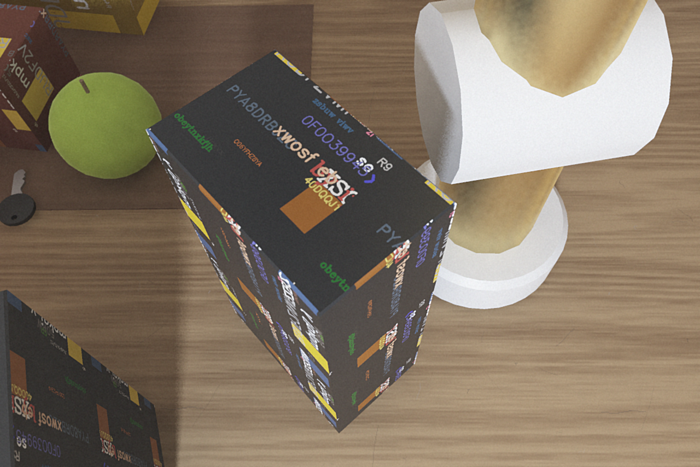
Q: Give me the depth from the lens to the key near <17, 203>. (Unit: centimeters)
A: roughly 40.1 centimeters
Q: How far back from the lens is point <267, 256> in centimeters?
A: roughly 18.5 centimeters
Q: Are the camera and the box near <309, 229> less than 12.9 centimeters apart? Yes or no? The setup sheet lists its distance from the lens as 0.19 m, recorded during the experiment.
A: no
